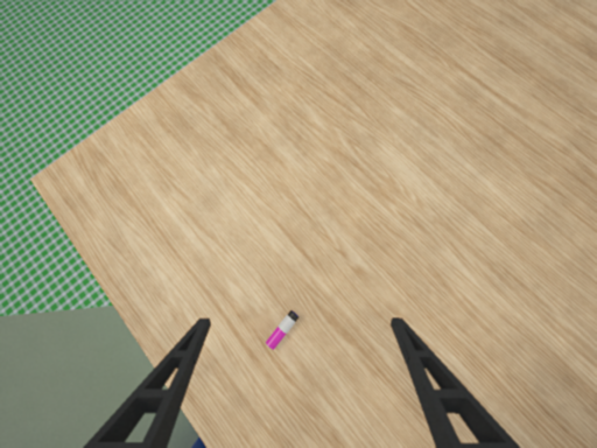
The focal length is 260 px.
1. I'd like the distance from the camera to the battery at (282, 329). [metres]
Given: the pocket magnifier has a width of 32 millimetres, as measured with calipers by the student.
about 0.319 m
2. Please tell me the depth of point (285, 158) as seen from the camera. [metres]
about 0.39 m
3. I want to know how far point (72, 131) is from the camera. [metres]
about 1.305 m
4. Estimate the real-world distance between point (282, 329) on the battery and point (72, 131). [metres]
about 1.606 m
